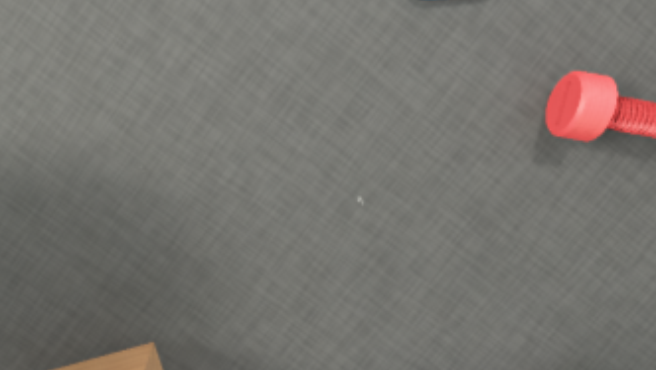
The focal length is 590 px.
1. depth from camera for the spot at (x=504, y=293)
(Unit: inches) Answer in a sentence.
The distance from the camera to the spot at (x=504, y=293) is 8.1 inches.
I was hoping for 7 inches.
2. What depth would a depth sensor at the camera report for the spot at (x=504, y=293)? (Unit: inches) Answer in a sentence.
Along the camera's viewing axis, the spot at (x=504, y=293) is 8.1 inches out.
